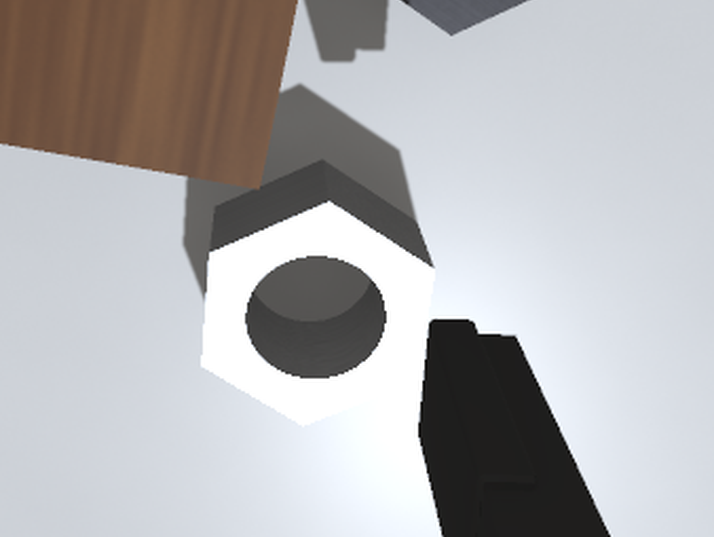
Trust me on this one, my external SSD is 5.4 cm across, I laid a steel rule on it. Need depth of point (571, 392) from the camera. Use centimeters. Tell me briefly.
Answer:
Around 20.4 cm.
